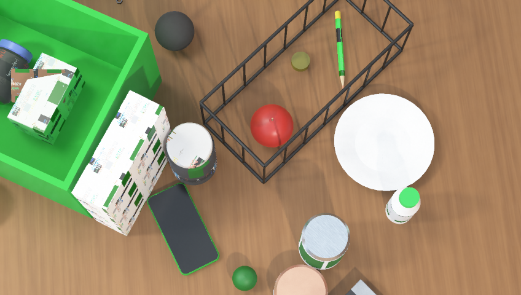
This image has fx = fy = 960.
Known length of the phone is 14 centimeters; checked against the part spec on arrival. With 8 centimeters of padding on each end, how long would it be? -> 30 centimeters
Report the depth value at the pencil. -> ~163 centimeters
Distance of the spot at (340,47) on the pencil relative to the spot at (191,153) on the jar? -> ~34 centimeters
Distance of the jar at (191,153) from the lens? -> ~146 centimeters
